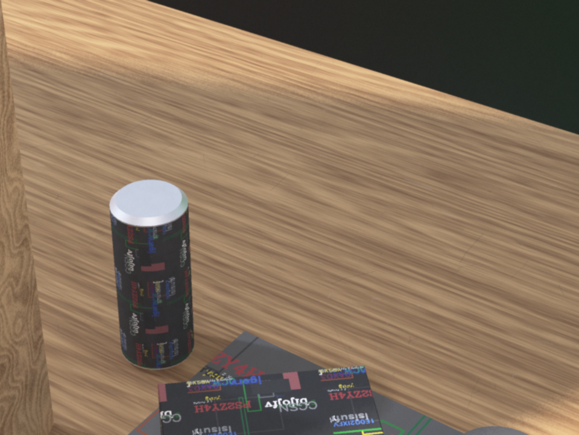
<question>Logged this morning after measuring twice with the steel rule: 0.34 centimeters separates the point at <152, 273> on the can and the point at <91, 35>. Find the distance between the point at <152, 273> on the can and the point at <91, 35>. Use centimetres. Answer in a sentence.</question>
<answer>0.34 centimeters can't be right. It looks like about 53 centimeters.</answer>
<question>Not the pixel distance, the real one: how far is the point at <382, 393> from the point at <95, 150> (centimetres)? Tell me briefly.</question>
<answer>About 39.3 centimeters.</answer>
